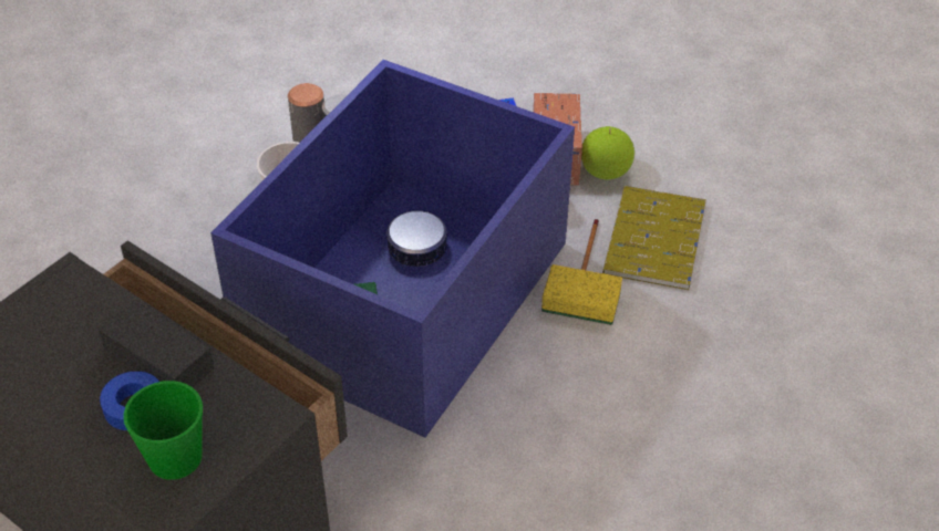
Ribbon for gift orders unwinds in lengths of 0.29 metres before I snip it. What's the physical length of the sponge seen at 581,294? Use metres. Probably 0.1 metres.
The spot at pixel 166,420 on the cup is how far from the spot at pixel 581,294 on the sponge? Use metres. I'd say 0.67 metres.
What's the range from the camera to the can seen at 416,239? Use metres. 1.87 metres from the camera.
